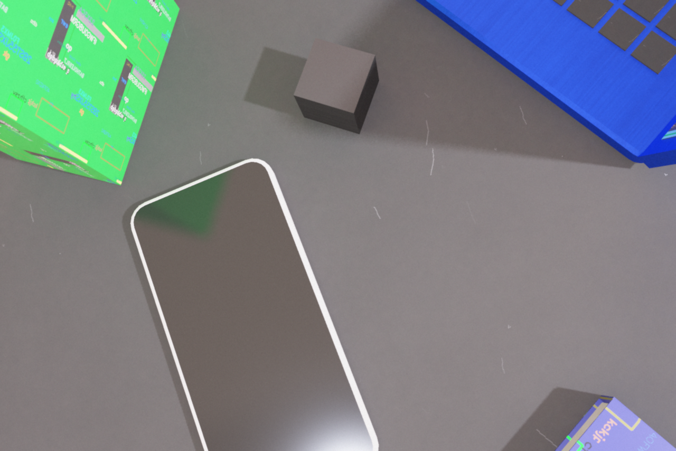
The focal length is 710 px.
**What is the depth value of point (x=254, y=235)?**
Approximately 34.9 cm

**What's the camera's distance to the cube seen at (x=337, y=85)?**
Approximately 33.6 cm

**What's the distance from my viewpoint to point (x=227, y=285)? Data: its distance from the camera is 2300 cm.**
Roughly 34.6 cm. The 2300 cm figure must have the wrong number or unit.

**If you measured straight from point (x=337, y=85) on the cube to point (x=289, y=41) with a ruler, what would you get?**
Approximately 5.8 cm

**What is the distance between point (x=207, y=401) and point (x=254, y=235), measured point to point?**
Approximately 8.2 cm

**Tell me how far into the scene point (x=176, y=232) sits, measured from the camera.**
Approximately 35.5 cm

